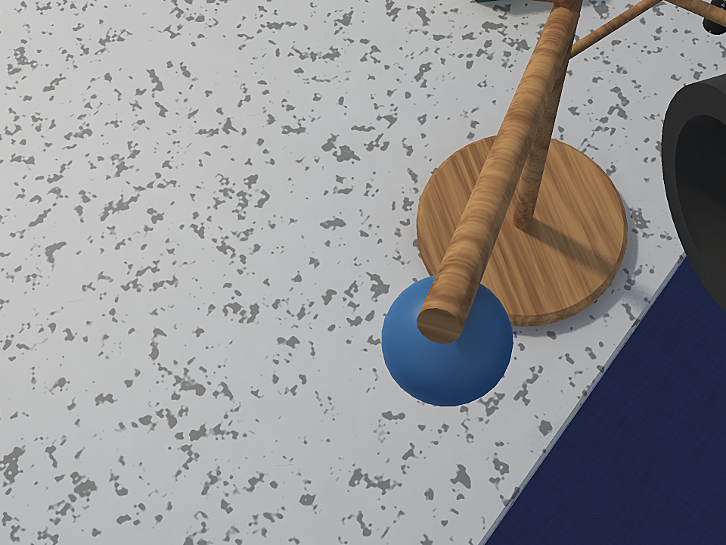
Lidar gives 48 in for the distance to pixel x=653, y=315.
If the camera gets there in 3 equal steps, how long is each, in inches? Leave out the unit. 16
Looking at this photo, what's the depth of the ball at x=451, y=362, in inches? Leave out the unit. 10.4
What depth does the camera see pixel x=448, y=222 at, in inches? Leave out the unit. 22.9
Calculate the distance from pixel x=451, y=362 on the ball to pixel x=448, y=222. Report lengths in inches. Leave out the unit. 12.8
